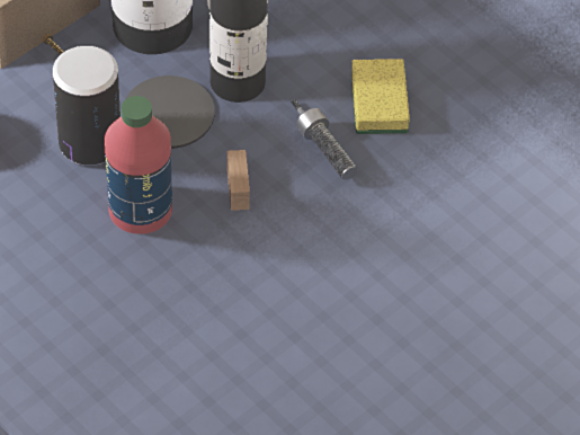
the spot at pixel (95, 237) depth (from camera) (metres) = 2.4
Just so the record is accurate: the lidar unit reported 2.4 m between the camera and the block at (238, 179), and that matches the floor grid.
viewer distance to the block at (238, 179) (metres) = 2.4
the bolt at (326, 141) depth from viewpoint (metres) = 2.4
